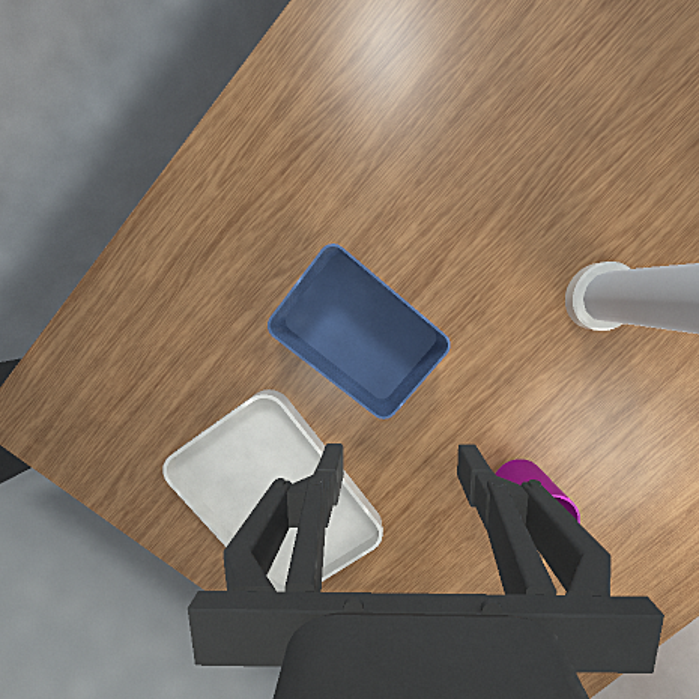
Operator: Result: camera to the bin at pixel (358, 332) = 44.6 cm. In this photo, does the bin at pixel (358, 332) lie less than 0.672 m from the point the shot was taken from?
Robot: yes
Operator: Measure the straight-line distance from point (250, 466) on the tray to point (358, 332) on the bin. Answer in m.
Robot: approx. 0.258 m
